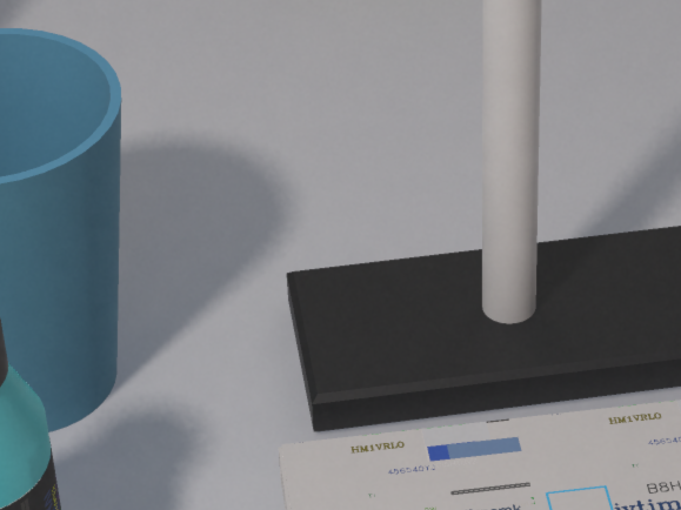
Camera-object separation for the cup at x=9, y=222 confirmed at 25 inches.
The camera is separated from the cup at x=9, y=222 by 25 inches.
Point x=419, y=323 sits 28 inches from the camera.
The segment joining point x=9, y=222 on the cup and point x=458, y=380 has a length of 5 inches.
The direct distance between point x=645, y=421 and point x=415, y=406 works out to 3 inches.
